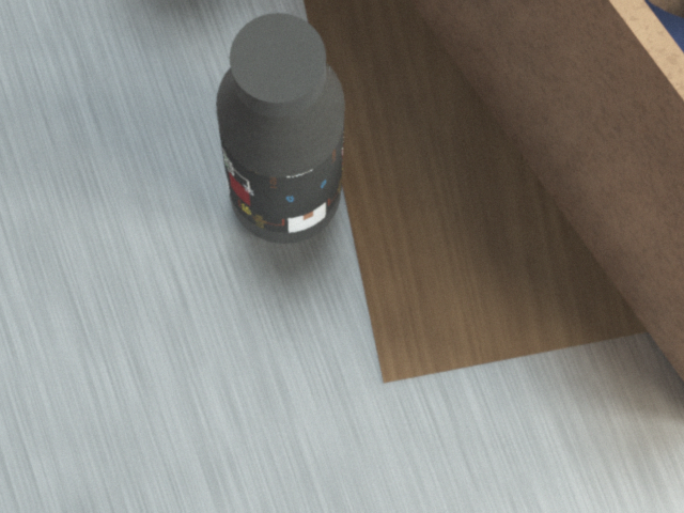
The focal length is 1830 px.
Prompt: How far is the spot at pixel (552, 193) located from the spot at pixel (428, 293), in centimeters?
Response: 6.1

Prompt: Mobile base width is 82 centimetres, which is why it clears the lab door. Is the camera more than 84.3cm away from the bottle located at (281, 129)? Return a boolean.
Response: false

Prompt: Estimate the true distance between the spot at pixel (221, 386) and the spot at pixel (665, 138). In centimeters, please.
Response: 20.4

